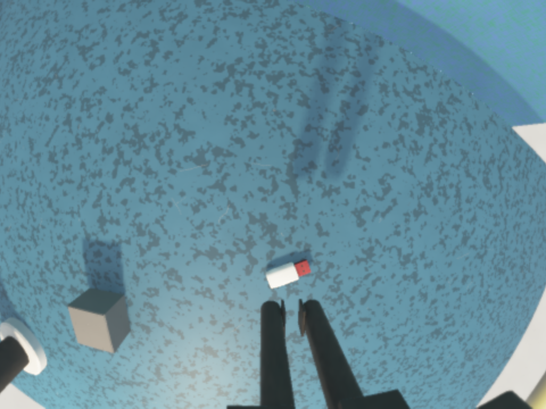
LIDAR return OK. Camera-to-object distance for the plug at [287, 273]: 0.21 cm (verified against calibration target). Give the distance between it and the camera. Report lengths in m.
About 0.21 meters, going by the photo. Is 0.21 cm a typo?

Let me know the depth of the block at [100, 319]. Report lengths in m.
Around 0.17 meters.

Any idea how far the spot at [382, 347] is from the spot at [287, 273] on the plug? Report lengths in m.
Around 0.16 meters.

